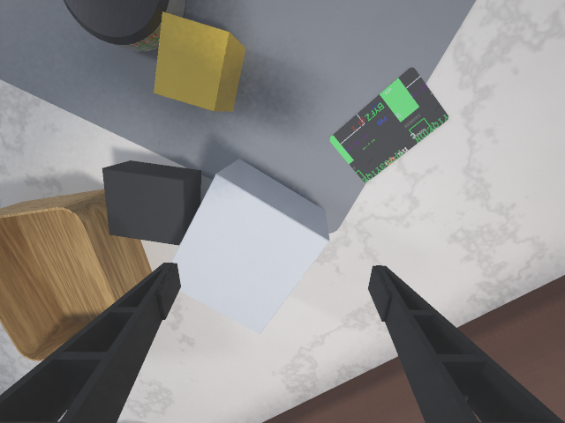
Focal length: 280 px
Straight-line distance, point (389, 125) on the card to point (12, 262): 41 centimetres.
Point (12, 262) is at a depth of 30 centimetres.
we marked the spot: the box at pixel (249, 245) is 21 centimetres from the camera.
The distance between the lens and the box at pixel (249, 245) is 21 centimetres.
